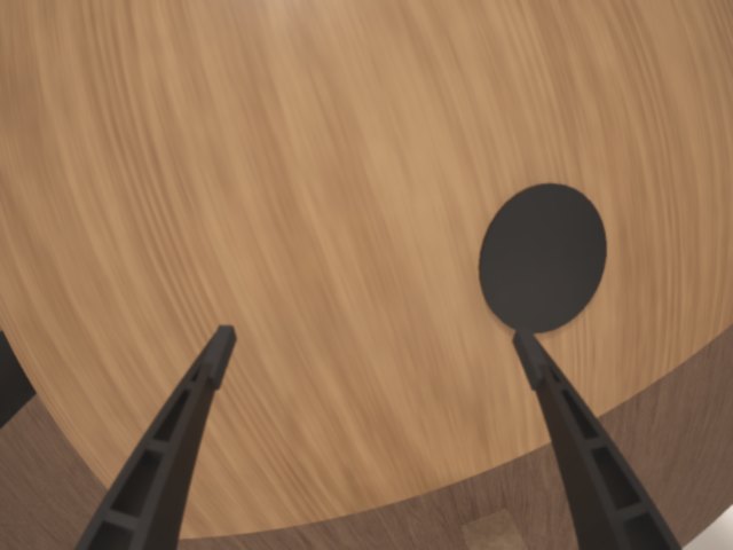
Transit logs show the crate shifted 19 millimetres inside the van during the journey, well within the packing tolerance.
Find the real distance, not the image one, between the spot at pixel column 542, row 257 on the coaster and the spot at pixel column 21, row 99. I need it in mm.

344 millimetres

